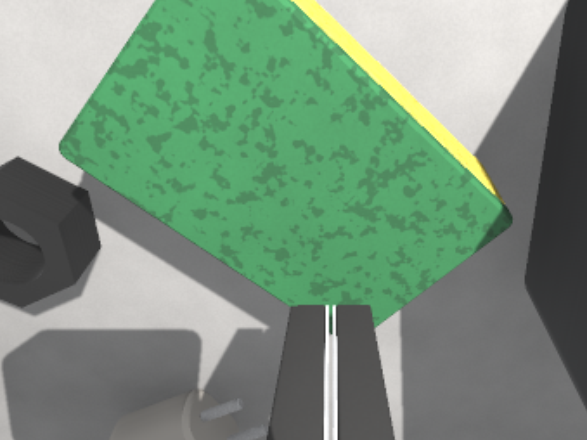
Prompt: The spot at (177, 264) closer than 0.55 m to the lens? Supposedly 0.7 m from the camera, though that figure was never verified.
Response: Yes

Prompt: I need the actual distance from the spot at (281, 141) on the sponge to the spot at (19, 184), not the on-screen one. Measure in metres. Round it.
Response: 0.09

